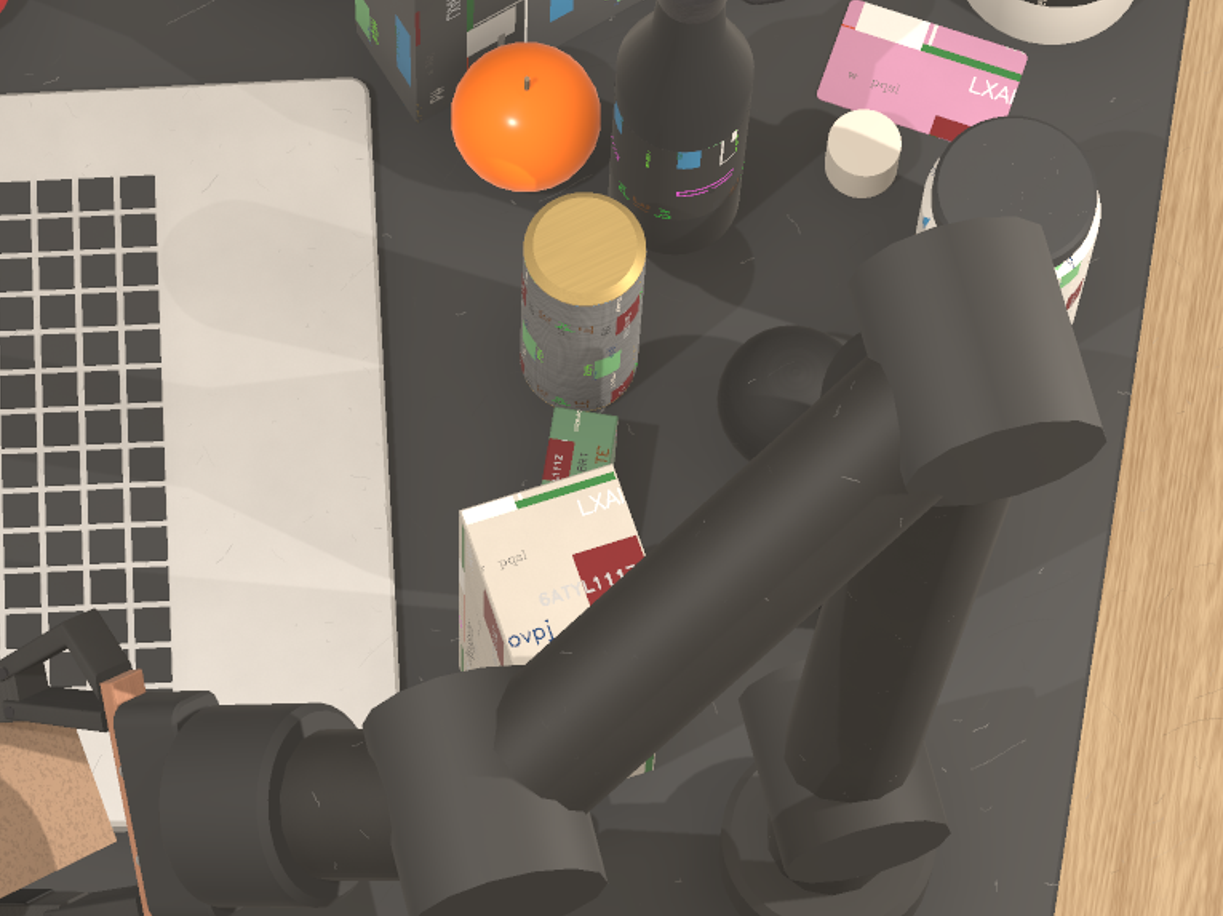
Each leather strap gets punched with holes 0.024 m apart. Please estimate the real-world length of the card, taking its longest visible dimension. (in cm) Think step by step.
Depth ≈ 258.2 cm
Edges: (833, 48), (1011, 104)
Apparent size = √((1011 - 833)² + (104 - 48)²) = 187 px
Focal length ≈ 5600 px
Physical size = depth · apparent size / focal length = 258.2 · 187 / 5600 = 8.6 cm
